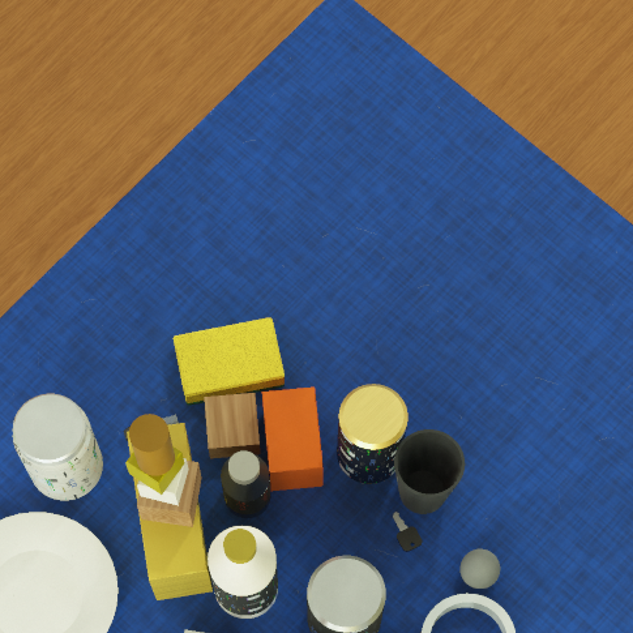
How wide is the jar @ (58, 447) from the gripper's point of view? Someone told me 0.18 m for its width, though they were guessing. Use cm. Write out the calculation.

Depth ~ 162.9 cm
Opposite edges: (23, 464), (92, 429)
Size in the image = sqrt((92 - 23)**2 + (464 - 429)**2) = 77 px
Focal length ~ 1700 px
Actual size = depth * size in the image / focal length = 162.9 * 77 / 1700 = 7.4 cm
